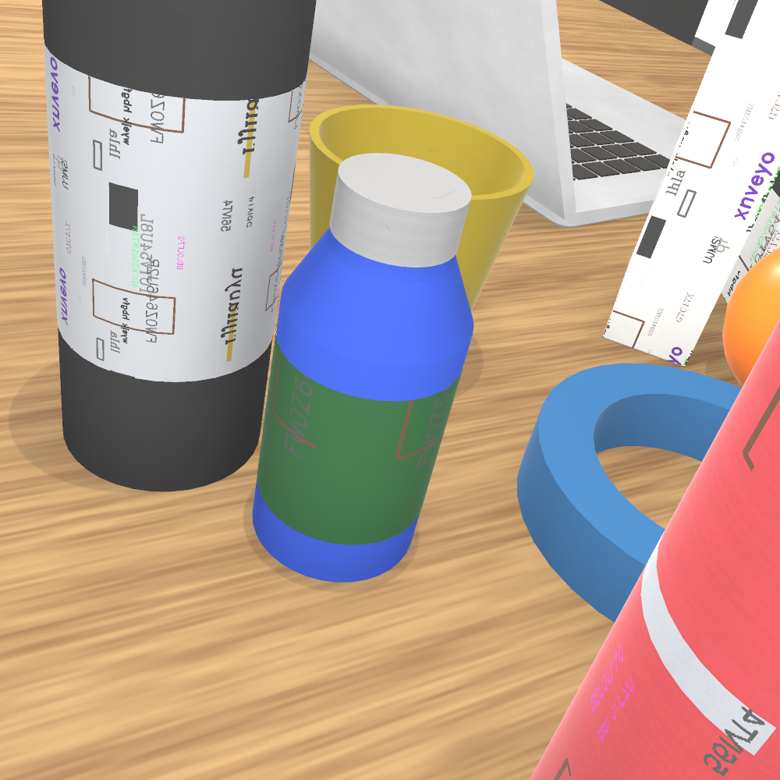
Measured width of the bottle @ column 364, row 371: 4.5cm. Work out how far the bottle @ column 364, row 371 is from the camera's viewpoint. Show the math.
True size ≈ 4.5 cm (as stated)
Edge pixels: (273, 355), (459, 381)
Apparent size = √((459 - 273)² + (381 - 355)²) = 188 px
Focal length ≈ 860 px
Distance = focal length · true size / apparent size = 860 · 4.5 / 188 = 20.6 cm
